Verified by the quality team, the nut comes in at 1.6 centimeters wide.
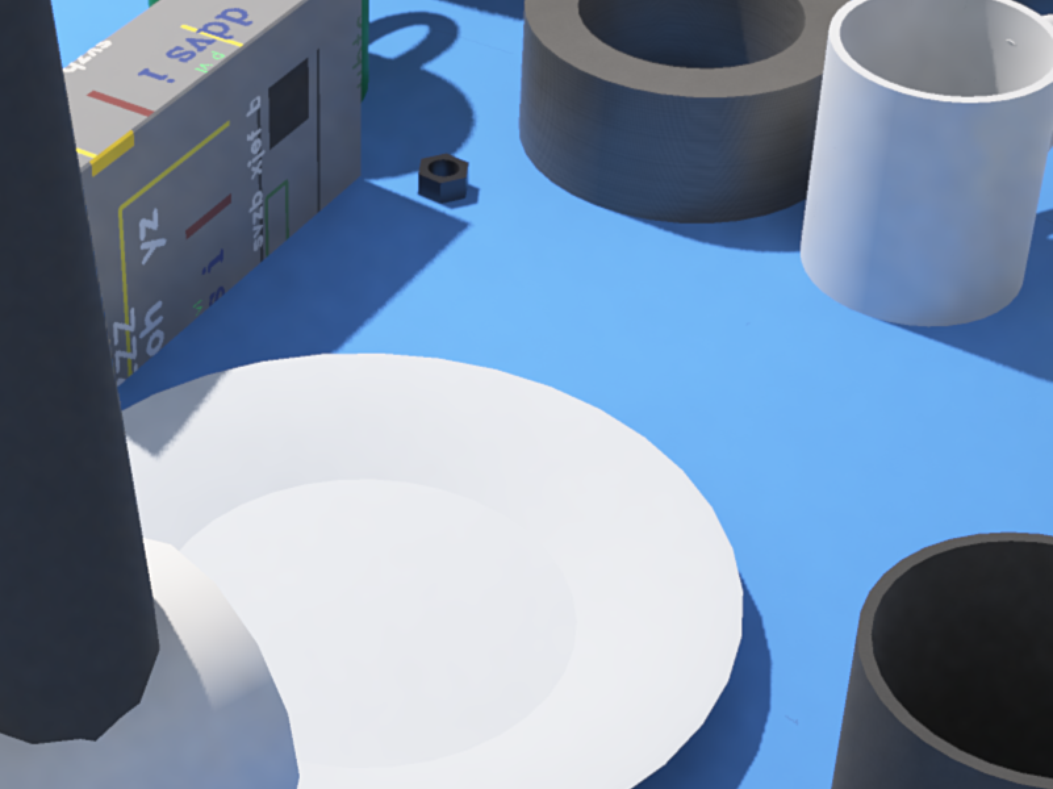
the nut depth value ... 85.4 centimeters
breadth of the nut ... 1.6 centimeters
